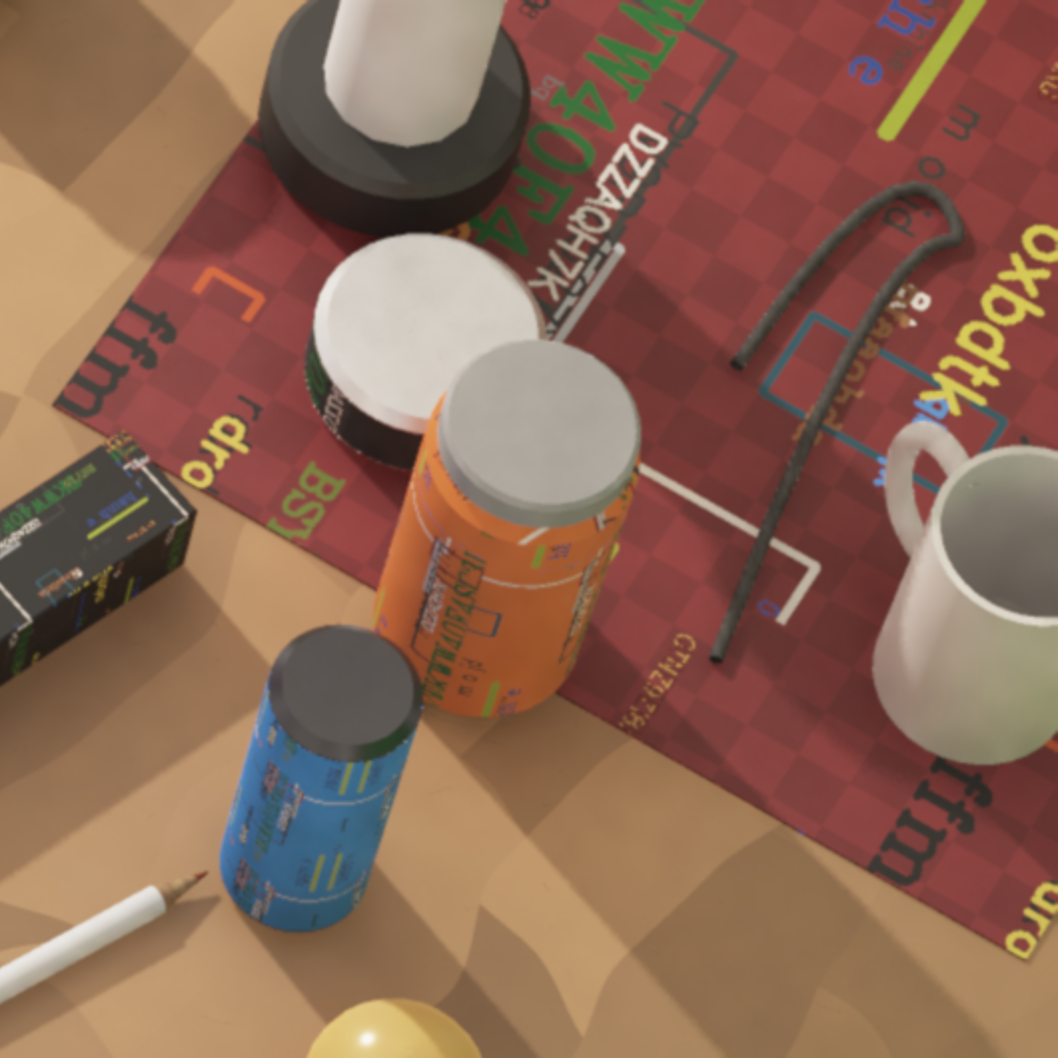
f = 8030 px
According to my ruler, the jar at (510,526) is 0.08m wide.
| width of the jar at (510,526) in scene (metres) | 0.08 |
